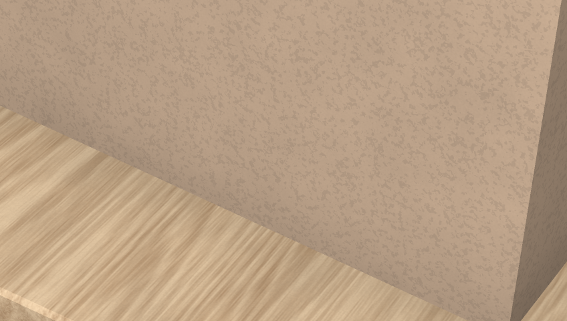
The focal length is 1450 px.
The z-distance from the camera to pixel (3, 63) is 24.3 inches.
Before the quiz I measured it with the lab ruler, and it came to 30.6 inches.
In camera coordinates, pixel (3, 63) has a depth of 30.6 inches.
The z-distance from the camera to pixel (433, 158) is 24.9 inches.
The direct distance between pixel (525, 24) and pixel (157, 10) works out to 7.7 inches.
